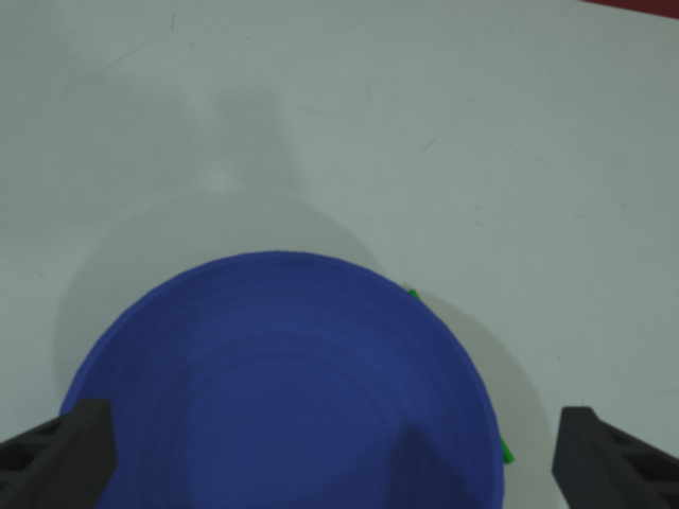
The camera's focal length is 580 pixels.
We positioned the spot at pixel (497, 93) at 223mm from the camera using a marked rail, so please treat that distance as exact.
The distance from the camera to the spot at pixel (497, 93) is 223mm.
